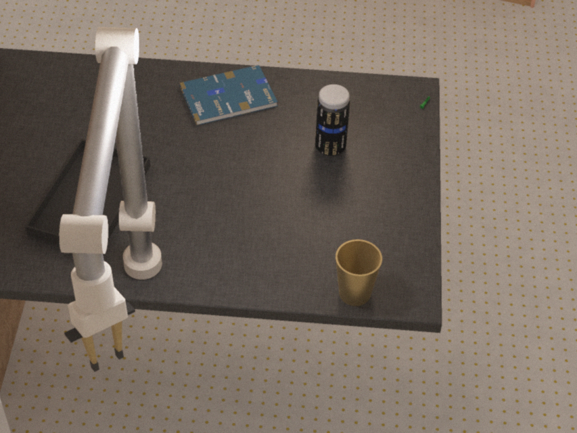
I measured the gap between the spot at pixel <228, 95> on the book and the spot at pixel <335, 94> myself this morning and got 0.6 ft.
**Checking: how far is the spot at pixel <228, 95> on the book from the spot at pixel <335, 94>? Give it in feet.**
0.6 ft

